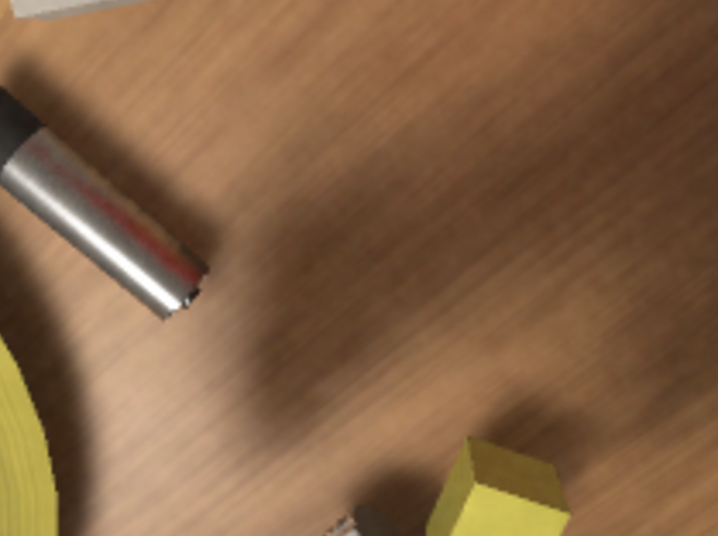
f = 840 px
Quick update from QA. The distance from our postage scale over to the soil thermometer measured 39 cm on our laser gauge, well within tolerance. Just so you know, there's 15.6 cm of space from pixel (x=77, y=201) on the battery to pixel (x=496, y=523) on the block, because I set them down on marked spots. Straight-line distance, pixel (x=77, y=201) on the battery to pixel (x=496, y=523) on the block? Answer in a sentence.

The stated value is 15.6 cm.

